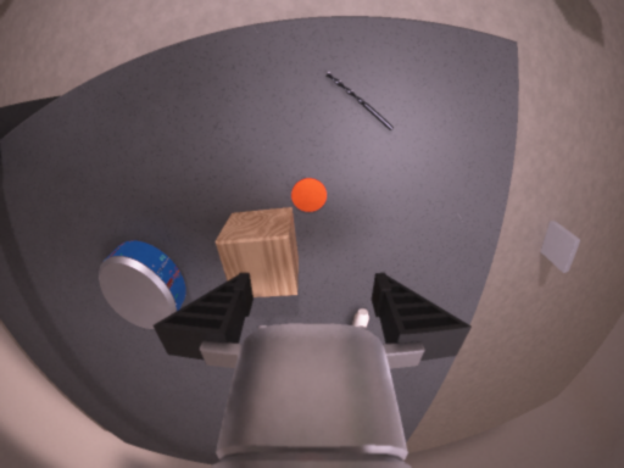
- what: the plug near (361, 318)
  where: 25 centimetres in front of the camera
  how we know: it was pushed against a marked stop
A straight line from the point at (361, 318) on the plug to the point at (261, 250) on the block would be 13.5 centimetres long.
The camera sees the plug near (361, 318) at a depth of 25 centimetres.
